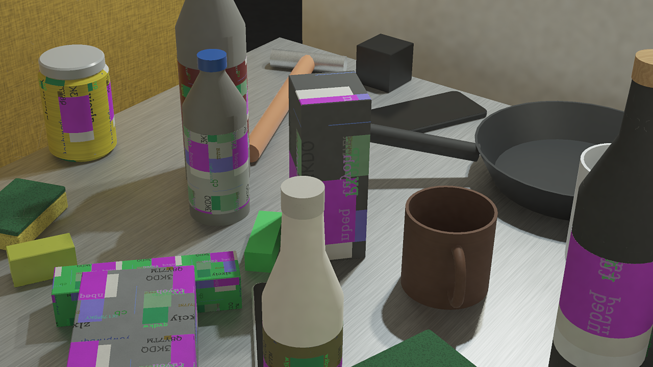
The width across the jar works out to 8 cm.
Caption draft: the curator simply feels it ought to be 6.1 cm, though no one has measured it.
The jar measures 8 cm across.
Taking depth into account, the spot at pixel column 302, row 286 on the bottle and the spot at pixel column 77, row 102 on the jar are 54 cm apart.
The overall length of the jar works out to 14 cm.
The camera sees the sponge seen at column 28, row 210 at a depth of 99.4 cm.
